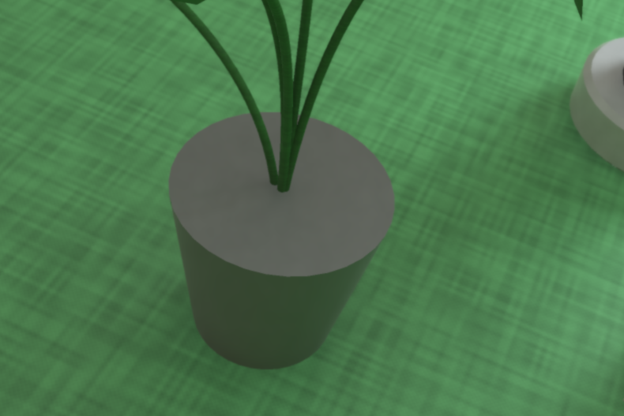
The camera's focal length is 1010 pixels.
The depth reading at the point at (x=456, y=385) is 19.8 in.
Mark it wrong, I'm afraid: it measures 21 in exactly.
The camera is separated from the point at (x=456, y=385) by 21 in.
